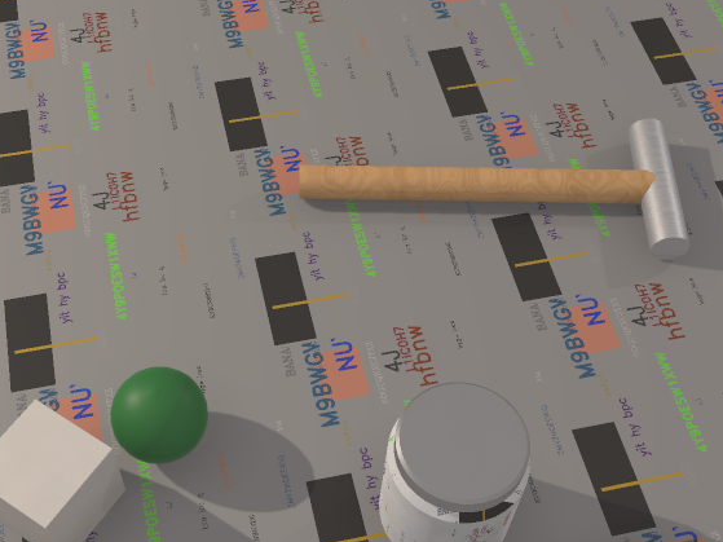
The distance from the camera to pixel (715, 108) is 0.888m.
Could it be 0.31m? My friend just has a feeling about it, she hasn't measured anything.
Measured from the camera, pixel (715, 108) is 0.888m away.
